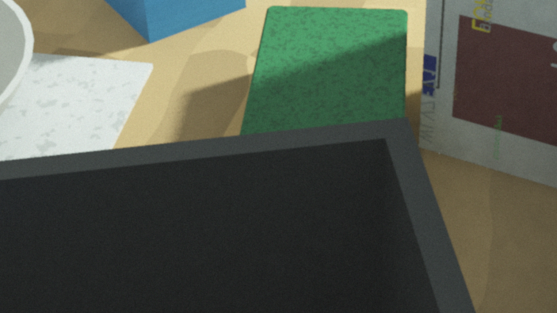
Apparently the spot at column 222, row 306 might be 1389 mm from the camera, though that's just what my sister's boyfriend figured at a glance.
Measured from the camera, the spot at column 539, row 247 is 384 mm away.
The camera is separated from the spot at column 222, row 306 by 351 mm.
